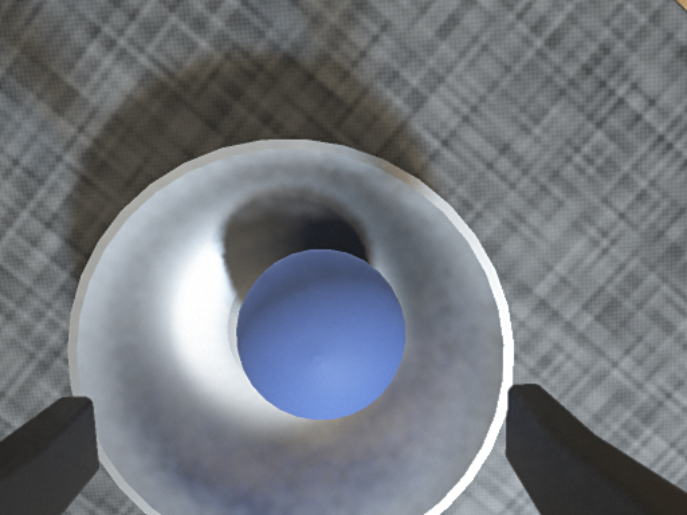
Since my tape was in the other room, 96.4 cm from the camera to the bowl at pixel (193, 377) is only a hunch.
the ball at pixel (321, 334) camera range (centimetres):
16.7
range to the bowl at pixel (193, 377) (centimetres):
22.5
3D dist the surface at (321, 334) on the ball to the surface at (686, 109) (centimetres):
16.4
